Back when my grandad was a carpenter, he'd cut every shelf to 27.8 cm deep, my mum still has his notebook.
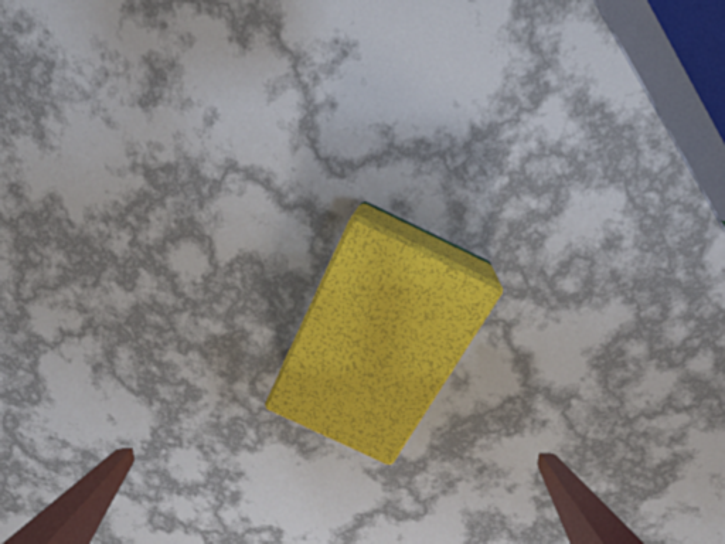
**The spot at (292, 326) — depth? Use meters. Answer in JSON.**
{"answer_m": 0.238}

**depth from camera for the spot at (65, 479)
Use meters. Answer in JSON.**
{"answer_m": 0.299}

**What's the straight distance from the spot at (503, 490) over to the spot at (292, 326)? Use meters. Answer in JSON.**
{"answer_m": 0.156}

